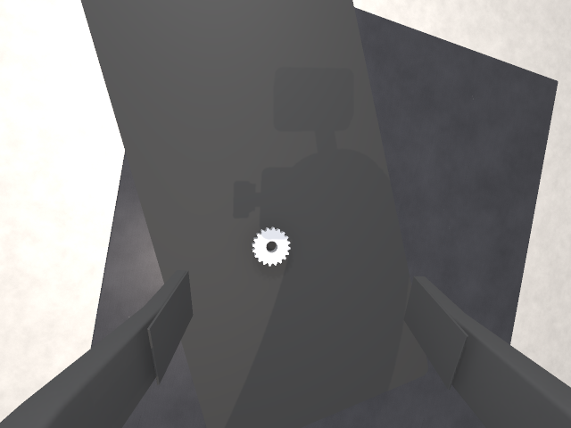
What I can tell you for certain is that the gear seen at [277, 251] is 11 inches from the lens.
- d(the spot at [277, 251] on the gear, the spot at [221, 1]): 11 inches
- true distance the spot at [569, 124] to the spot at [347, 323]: 66 inches
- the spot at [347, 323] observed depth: 12 inches
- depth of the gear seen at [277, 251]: 11 inches
